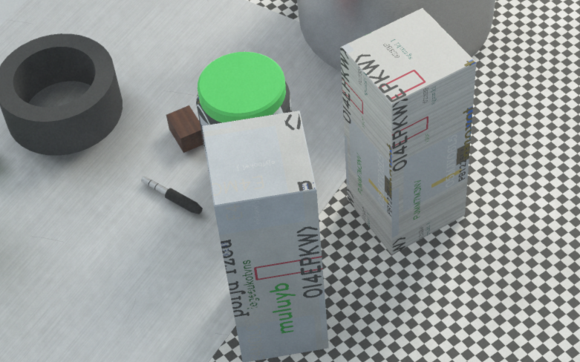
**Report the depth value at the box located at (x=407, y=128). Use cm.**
95.3 cm.

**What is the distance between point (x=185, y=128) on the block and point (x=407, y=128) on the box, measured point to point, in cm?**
26.9 cm.

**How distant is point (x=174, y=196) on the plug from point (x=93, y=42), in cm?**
18 cm.

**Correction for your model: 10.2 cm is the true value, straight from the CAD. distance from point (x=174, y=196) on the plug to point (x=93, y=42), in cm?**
10.2 cm.

